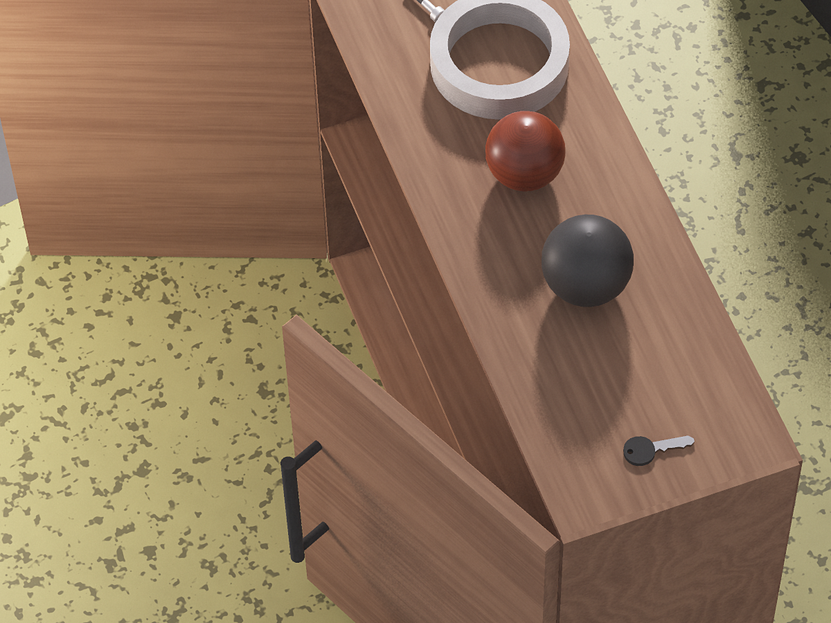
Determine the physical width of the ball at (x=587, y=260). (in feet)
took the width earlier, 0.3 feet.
0.3 feet
